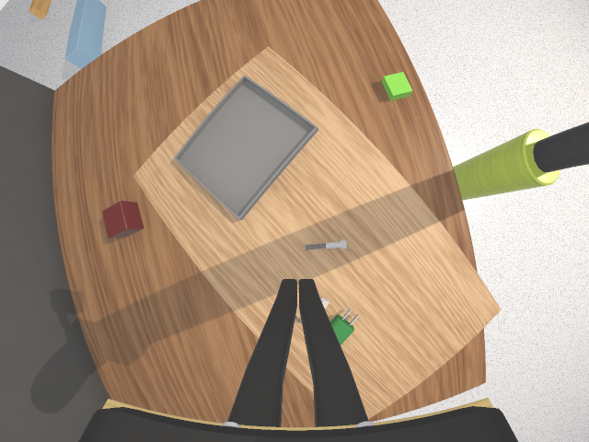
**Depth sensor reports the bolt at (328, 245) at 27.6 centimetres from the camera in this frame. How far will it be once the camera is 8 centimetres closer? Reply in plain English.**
That would be 19.6 centimetres.

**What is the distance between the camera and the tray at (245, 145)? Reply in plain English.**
That's 29.3 centimetres.

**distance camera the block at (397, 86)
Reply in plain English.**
26.3 centimetres.

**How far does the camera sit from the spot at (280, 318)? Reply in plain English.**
9.5 centimetres.

